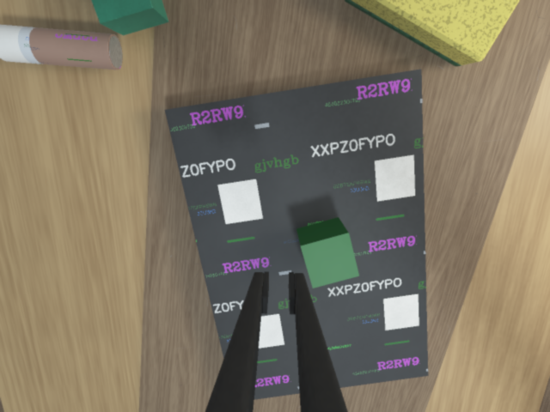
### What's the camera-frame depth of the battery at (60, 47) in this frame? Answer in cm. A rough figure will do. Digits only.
20

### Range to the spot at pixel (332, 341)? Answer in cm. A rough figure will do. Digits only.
27

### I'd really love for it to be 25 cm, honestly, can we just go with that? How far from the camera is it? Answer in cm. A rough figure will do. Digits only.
27

